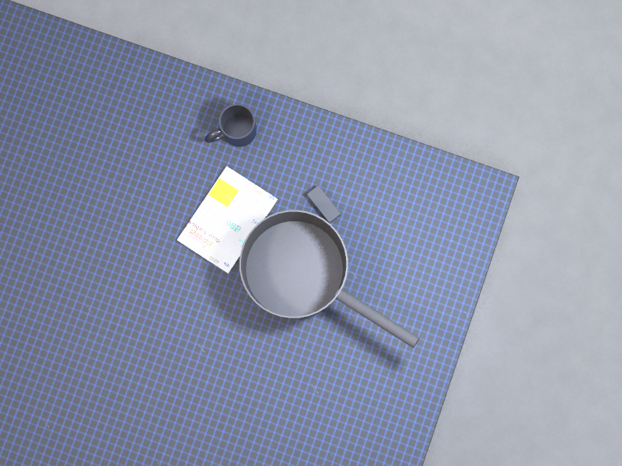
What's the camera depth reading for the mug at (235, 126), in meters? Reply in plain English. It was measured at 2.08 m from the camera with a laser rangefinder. From what you told me, 2.08 m.
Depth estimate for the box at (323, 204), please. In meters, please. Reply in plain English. 2.04 m from the camera.
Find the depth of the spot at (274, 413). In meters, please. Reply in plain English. The camera is 2.02 m from the spot at (274, 413).
